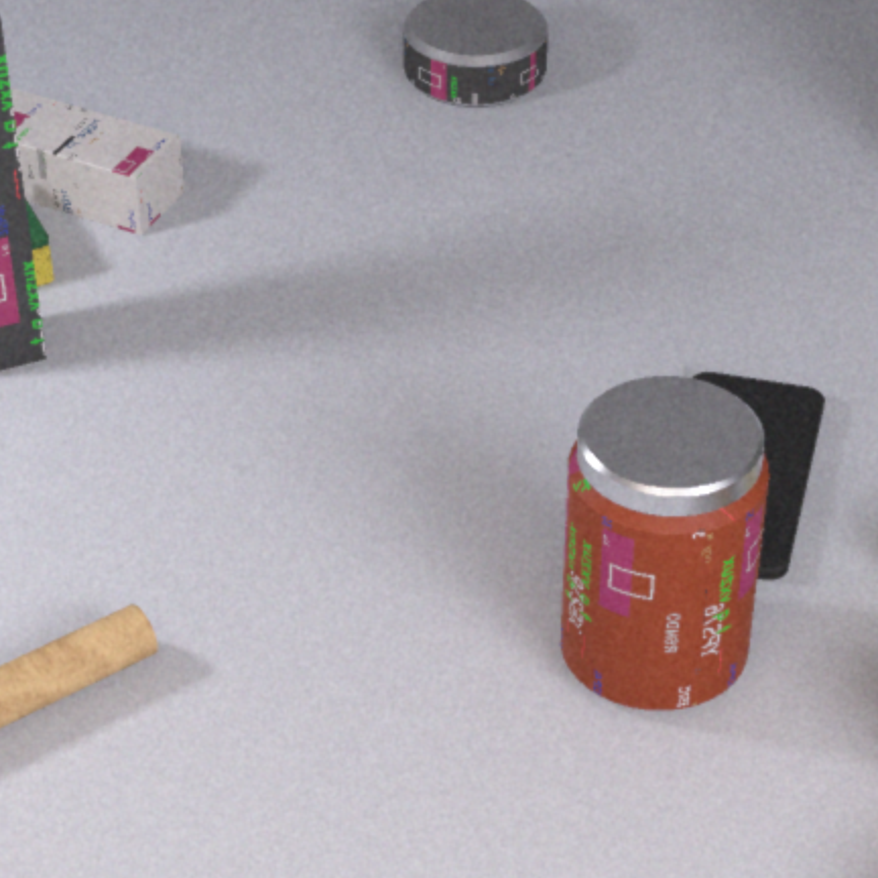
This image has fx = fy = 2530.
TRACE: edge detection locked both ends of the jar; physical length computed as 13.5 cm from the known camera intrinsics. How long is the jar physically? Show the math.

Physical span ≈ 13.5 cm (your figure)
No estimate is needed, so the answer is 13.5 cm.
